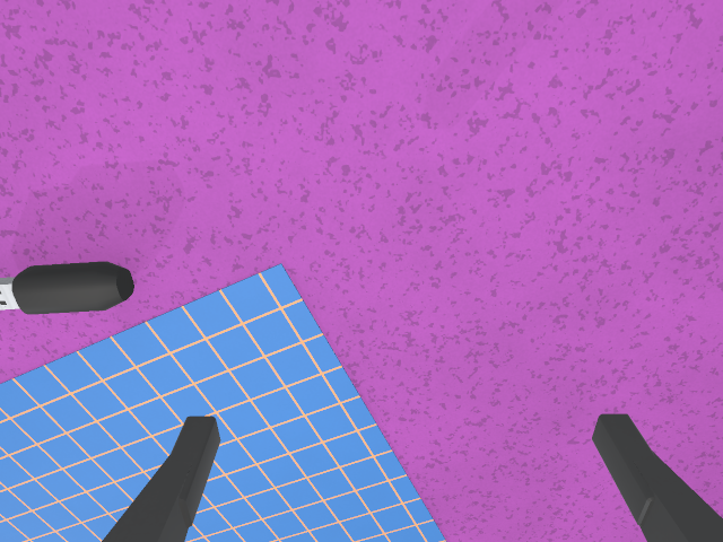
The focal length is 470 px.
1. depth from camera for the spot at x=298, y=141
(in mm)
roughly 123 mm
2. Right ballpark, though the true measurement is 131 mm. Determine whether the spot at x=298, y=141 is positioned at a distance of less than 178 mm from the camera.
yes
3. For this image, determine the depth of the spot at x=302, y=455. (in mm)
roughly 184 mm
